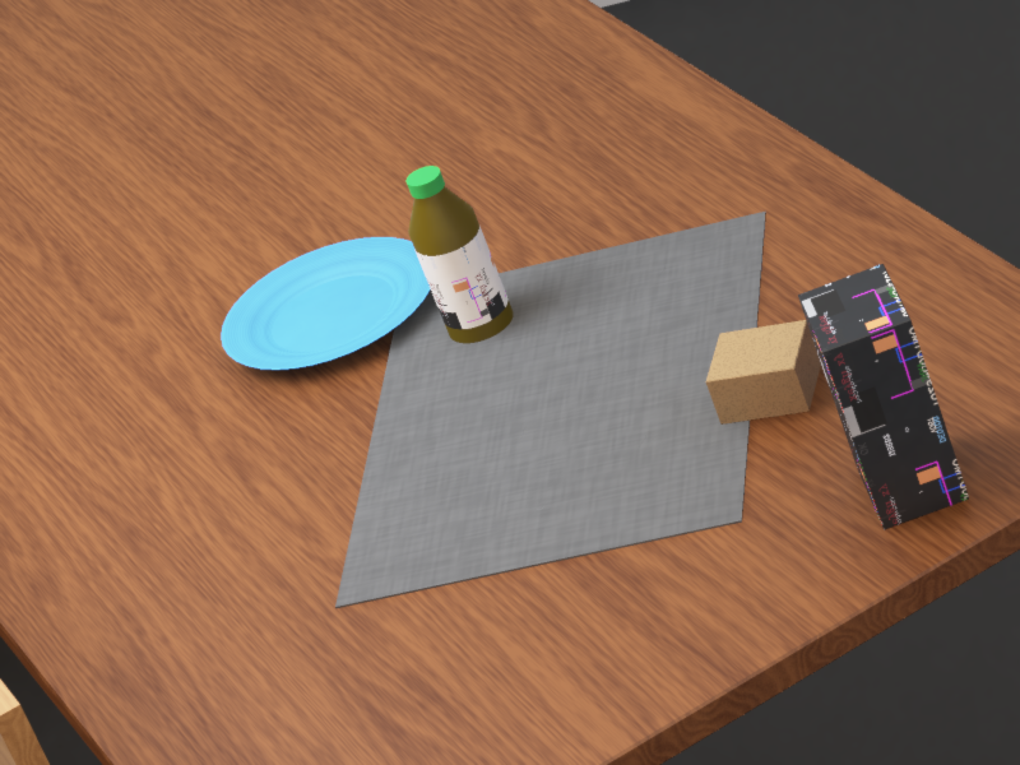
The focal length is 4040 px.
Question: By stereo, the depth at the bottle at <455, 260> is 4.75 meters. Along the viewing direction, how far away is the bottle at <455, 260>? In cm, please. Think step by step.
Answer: Distance from the camera: about 475.0 cm (your figure)
There's nothing to calculate: the depth is 475.0 cm.
